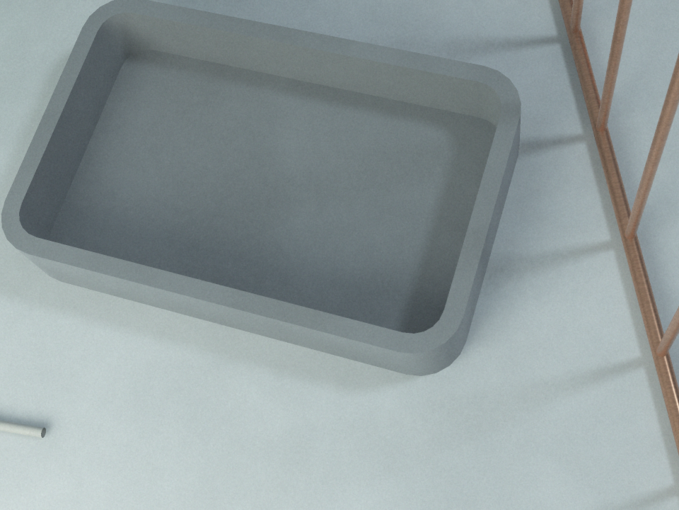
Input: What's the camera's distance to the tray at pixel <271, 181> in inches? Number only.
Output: 16.2
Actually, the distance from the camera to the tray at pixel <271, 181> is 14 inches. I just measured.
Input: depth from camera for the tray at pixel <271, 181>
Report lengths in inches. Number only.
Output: 14
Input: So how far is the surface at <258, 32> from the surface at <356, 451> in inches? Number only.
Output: 5.7
